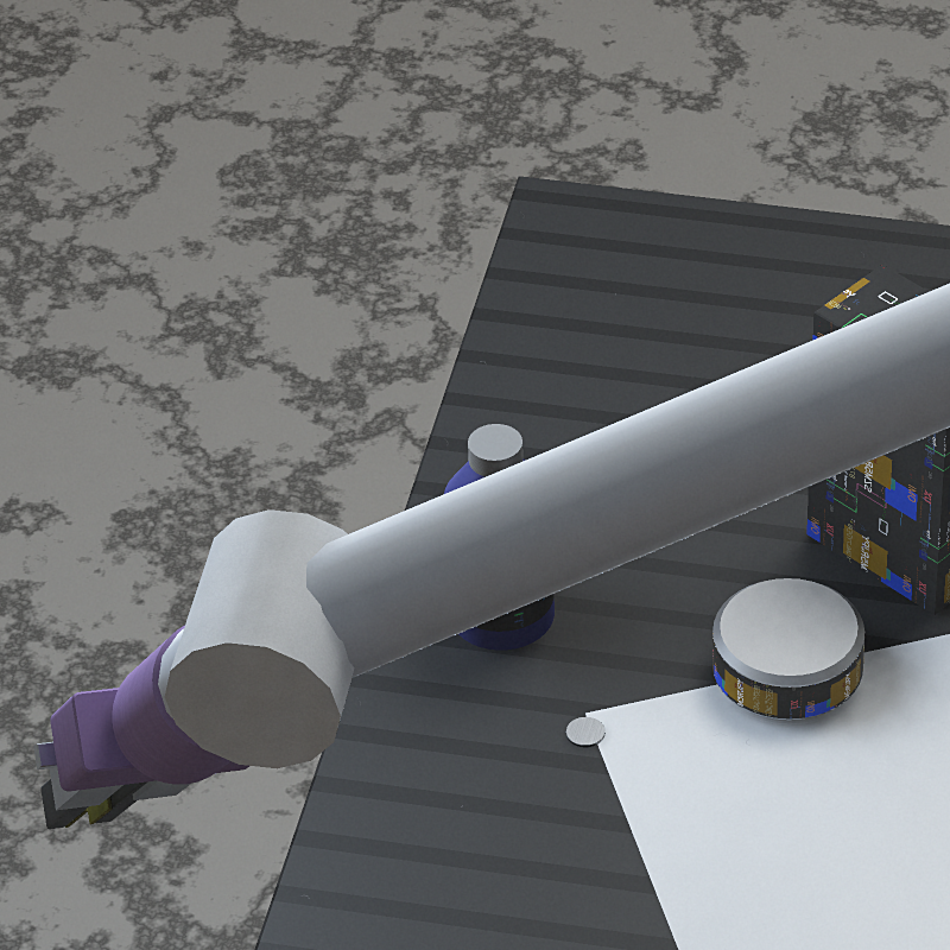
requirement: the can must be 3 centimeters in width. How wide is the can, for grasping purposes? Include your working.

Distance ≈ 217.3 cm
Opposite edges: (713, 648), (863, 648)
Size in the image = 863 - 713 = 150 px
Focal length ≈ 3910 px
True size = distance * size in the image / focal length = 217.3 * 150 / 3910 = 8.3 cm
